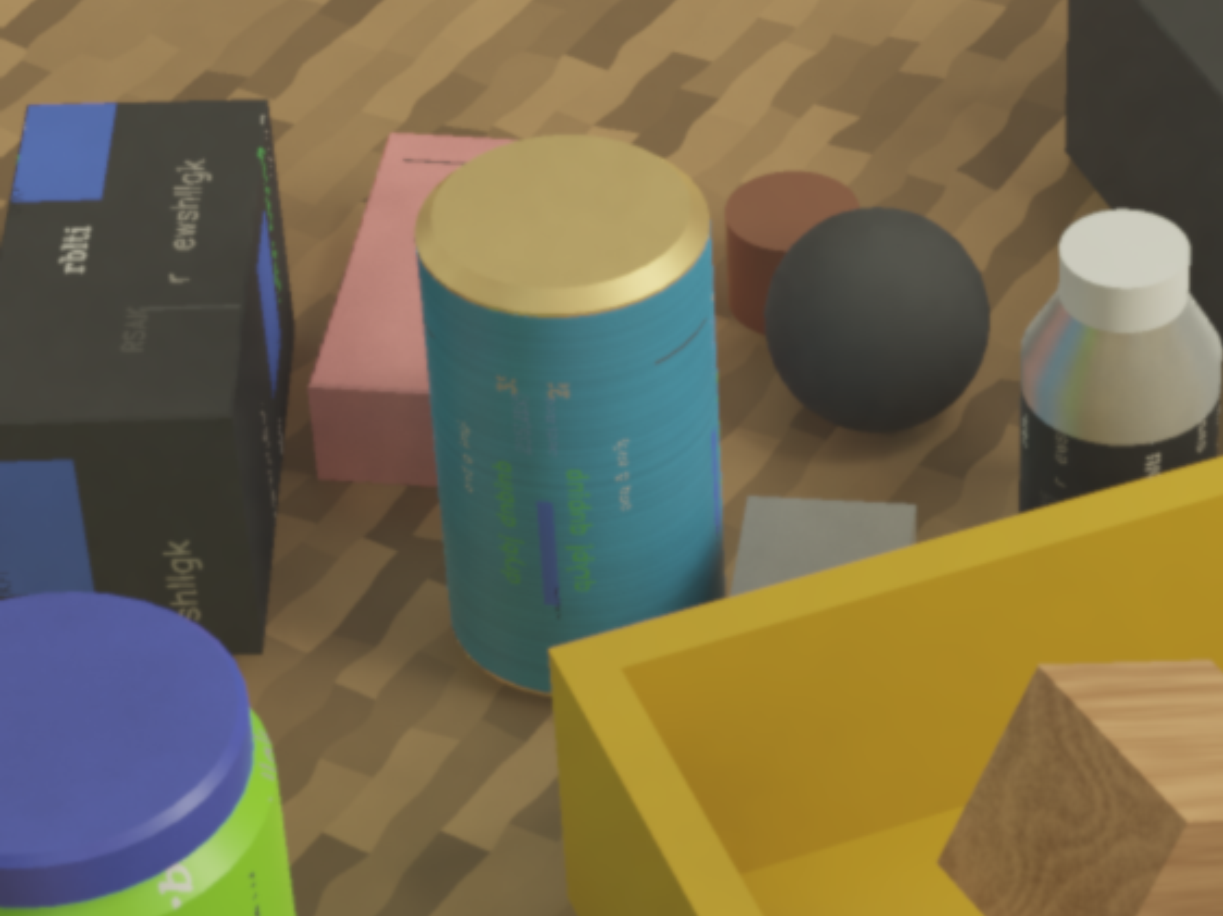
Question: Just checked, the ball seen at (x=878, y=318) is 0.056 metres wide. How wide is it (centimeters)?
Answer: 5.6 cm

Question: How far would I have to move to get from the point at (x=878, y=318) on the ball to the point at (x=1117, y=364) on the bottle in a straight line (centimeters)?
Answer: 8.7 cm

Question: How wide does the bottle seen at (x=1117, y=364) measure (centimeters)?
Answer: 4.7 cm

